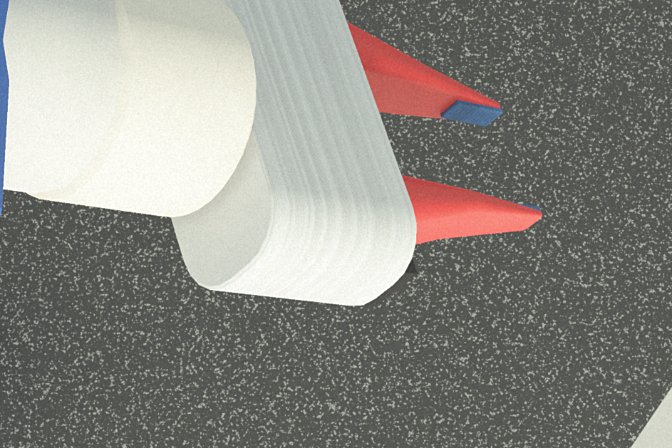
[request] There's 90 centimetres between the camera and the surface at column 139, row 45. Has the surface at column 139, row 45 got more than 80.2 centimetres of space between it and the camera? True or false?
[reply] True.
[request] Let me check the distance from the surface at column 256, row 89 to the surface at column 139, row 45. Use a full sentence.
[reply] Measured in 3D, the distance from the surface at column 256, row 89 to the surface at column 139, row 45 is 8.1 centimetres.
